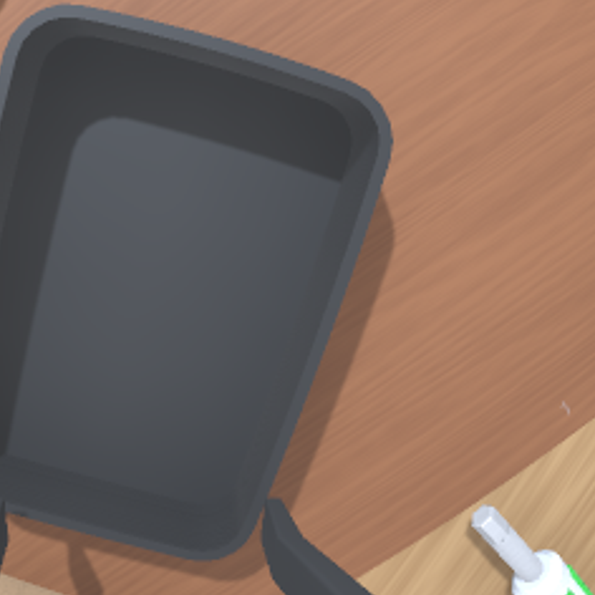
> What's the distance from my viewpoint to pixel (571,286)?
18.6 centimeters.
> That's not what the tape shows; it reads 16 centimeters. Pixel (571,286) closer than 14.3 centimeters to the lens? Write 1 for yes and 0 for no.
0
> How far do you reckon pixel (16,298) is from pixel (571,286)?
13.3 centimeters.
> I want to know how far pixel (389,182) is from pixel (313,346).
4.4 centimeters.
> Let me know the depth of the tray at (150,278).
14 centimeters.
